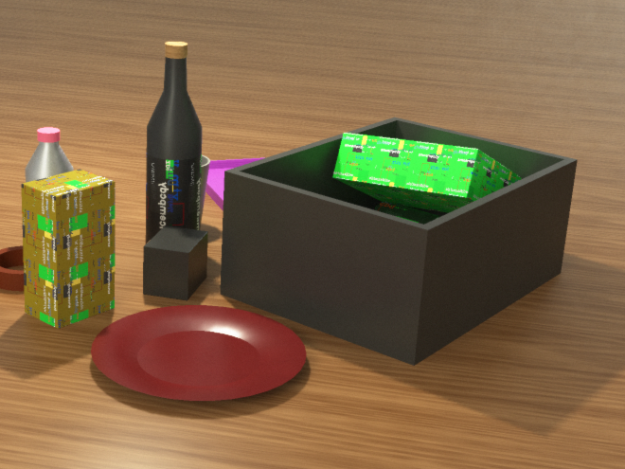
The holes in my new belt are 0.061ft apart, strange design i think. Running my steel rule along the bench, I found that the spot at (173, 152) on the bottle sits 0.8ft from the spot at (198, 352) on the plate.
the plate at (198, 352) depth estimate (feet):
3.3
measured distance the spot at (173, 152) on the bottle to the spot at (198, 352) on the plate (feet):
0.8
